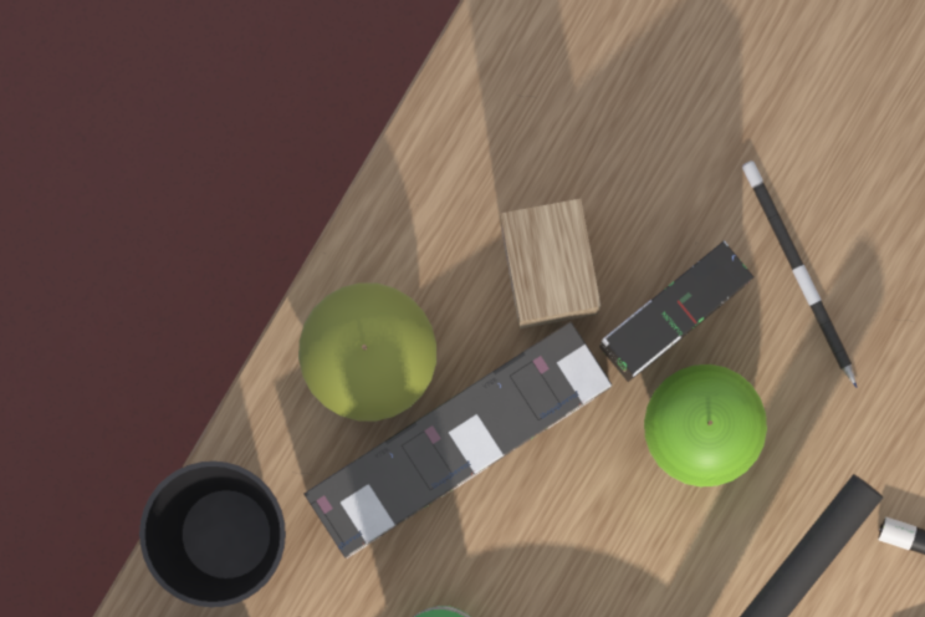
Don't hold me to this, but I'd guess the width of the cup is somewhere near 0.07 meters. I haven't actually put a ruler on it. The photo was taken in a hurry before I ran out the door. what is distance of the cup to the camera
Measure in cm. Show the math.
Real size: about 8.5 cm
Edge pixels: (139, 534), (285, 534)
Apparent size = 285 - 139 = 146 px
Focal length: about 2950 px
Depth = focal length * real size / apparent size = 2950 * 8.5 / 146 = 171.7 cm
